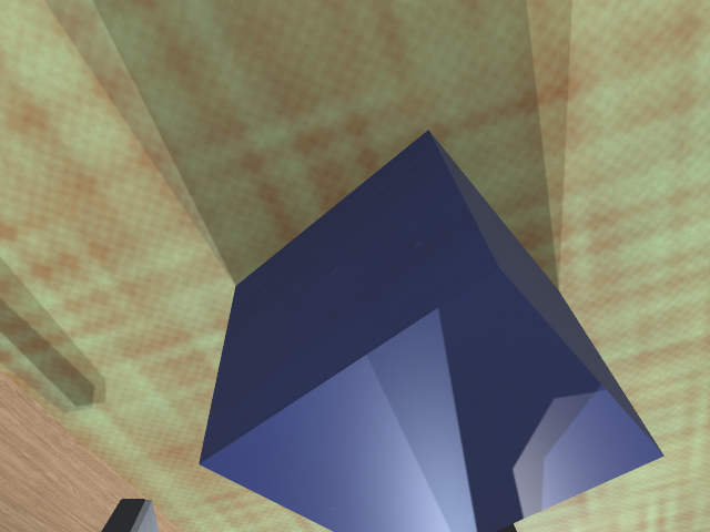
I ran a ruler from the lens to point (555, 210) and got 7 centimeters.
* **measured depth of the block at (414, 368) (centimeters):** 4.4
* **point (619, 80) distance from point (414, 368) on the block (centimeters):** 4.4
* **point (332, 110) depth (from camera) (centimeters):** 6
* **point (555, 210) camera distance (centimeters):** 7
